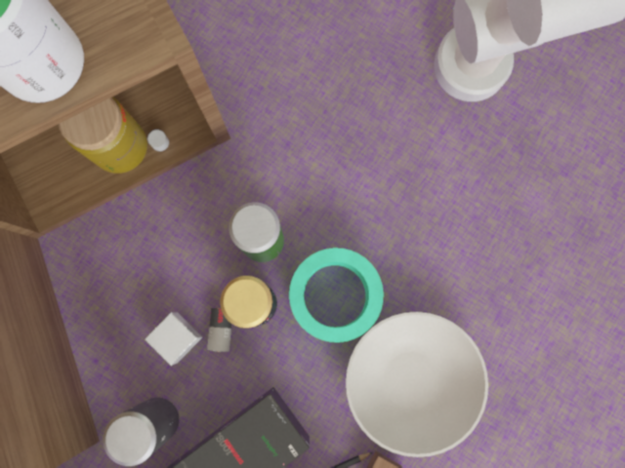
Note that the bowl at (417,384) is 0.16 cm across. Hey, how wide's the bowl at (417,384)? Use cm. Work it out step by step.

0.16 cm can't be right, so I'll go by the picture.
Depth ≈ 78.0 cm
Edge pixels: (366, 334), (467, 435)
Apparent size = √((467 - 366)² + (435 - 334)²) = 143 px
Focal length ≈ 680 px
Actual size = depth · apparent size / focal length = 78.0 · 143 / 680 = 16.4 cm
